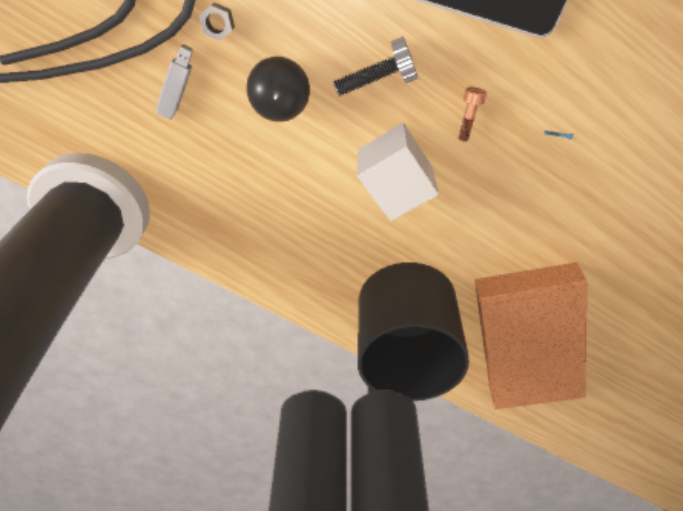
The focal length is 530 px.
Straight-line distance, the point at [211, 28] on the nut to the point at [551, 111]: 246 mm.
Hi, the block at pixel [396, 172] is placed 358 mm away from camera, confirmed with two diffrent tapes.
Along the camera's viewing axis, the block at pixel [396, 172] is 358 mm out.
